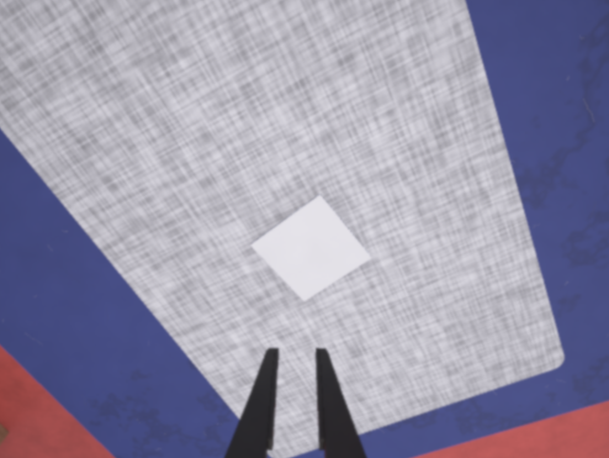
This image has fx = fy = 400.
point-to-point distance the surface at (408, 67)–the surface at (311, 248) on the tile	0.119 m
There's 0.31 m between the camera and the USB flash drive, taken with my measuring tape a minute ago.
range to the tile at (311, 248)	0.254 m
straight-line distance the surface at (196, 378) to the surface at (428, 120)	0.247 m
